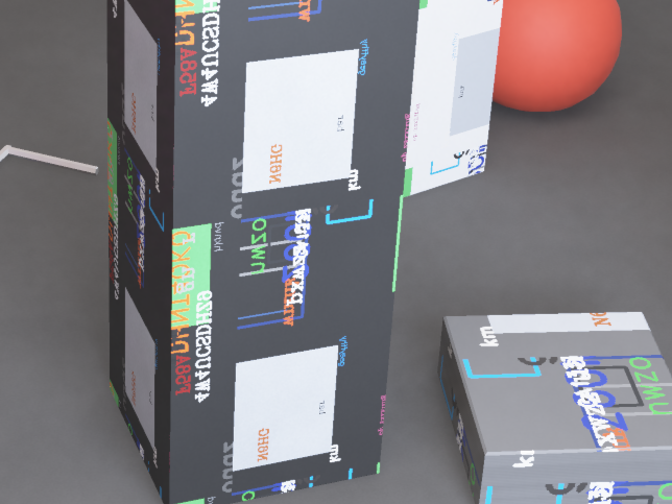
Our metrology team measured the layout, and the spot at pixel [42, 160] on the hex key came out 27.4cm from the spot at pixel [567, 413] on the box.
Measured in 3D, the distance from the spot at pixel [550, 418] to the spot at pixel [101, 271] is 19.5cm.
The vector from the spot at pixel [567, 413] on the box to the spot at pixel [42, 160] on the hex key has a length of 27.4cm.
